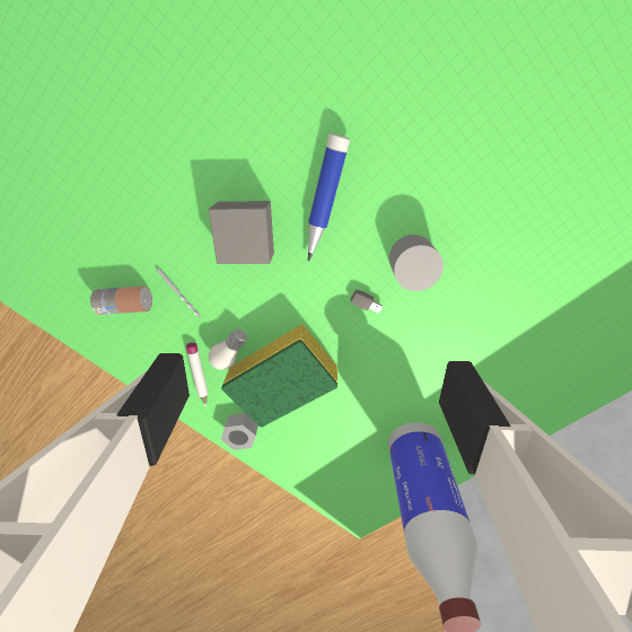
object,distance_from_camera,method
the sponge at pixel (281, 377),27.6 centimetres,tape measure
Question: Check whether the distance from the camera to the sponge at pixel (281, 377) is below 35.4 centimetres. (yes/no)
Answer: yes

